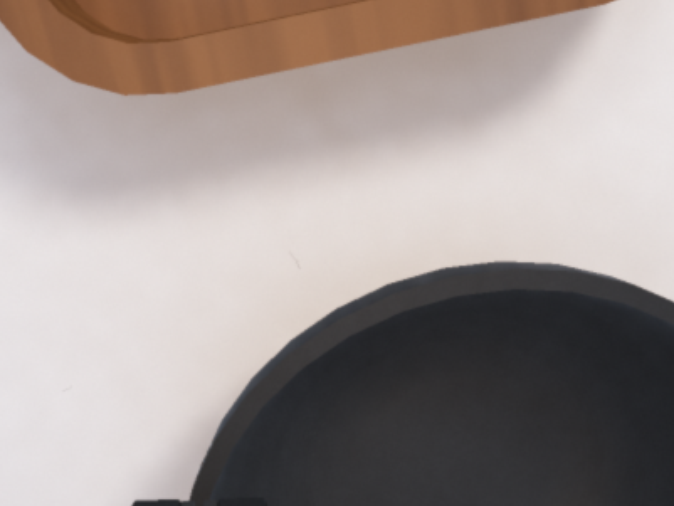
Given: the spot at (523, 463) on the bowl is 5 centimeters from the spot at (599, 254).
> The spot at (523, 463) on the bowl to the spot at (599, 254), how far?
5 centimeters.
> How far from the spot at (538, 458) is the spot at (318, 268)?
7 centimeters.
